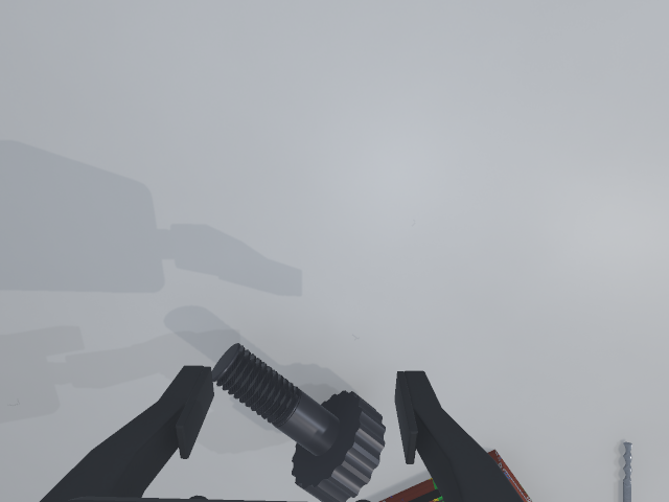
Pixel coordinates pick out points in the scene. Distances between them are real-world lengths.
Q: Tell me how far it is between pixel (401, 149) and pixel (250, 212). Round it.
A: about 7 cm
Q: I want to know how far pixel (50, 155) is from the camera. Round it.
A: about 16 cm
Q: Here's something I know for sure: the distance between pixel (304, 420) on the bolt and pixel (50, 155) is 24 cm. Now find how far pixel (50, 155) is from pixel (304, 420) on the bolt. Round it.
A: 24 cm
